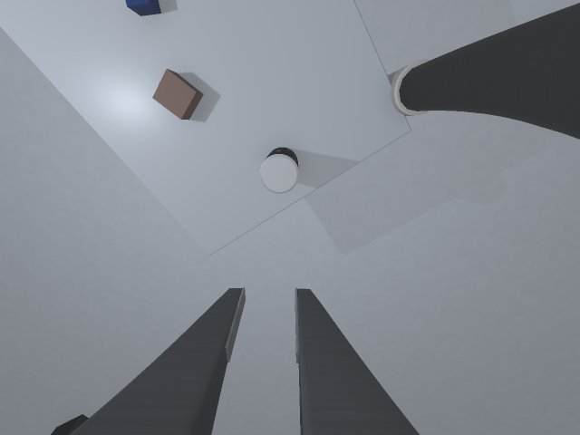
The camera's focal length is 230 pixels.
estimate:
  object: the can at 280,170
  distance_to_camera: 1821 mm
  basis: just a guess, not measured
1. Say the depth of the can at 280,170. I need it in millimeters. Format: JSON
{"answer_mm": 378}
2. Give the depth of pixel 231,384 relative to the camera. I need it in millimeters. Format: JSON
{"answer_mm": 1759}
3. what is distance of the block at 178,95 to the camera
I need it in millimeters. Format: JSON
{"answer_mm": 415}
